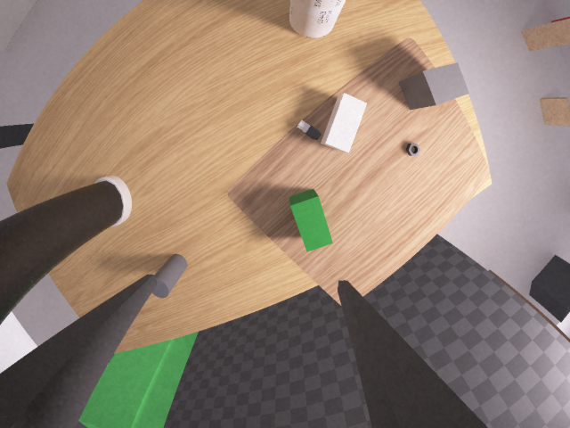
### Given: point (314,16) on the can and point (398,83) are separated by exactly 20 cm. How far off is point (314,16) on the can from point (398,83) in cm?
20 cm

